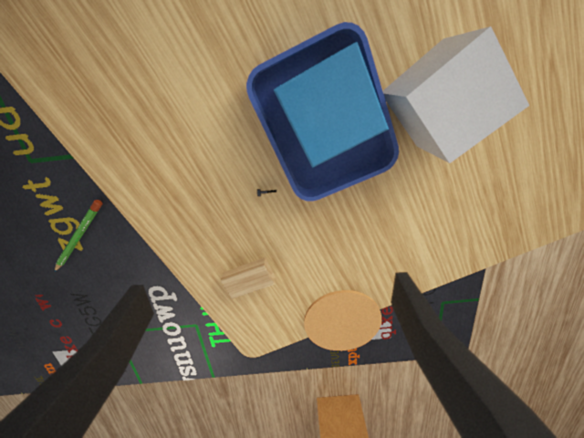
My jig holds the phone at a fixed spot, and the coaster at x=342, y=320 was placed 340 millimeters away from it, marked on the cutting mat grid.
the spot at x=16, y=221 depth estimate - 284 millimeters.
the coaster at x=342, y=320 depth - 340 millimeters.
